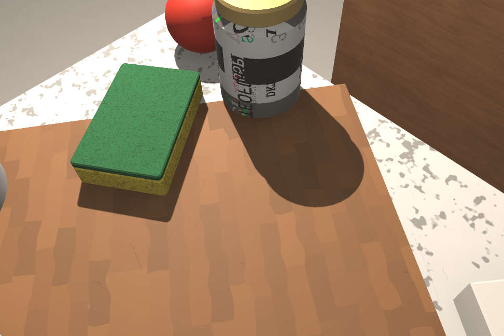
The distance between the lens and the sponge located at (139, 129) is 36.1 cm.
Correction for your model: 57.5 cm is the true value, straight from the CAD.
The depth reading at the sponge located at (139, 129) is 57.5 cm.
